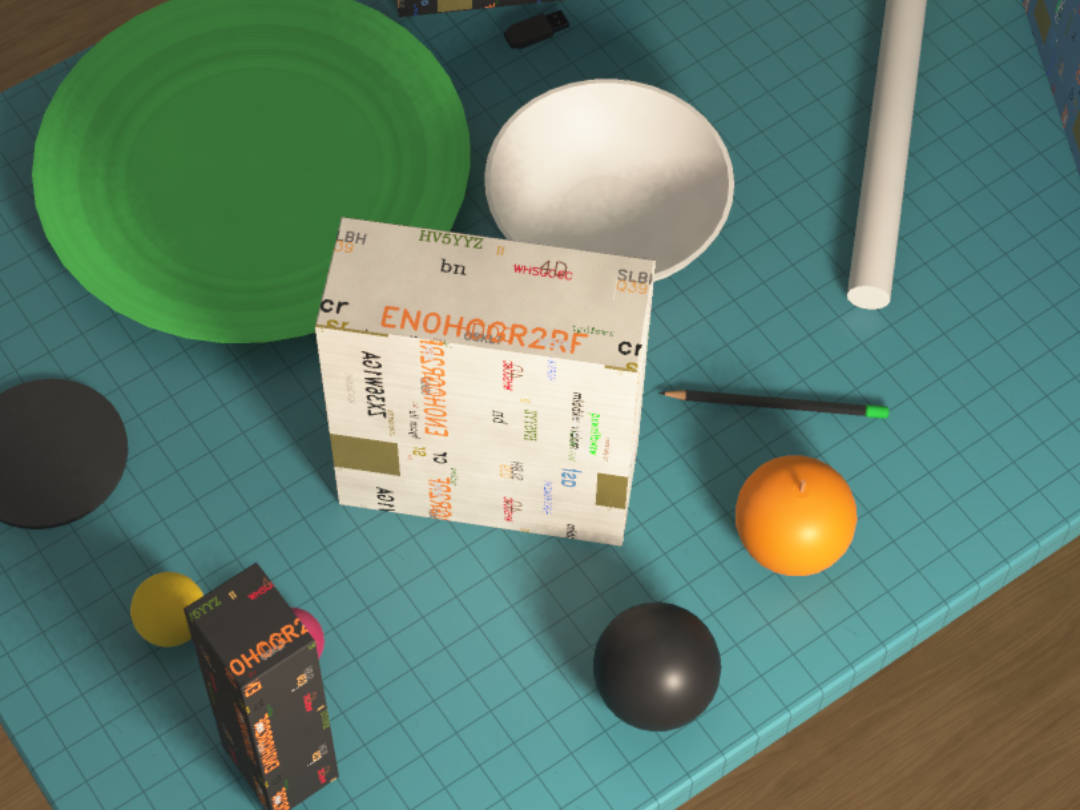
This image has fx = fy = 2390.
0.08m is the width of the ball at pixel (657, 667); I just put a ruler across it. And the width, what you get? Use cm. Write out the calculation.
Actual size ~ 8.0 cm (as stated)
So the width is 8.0 cm.
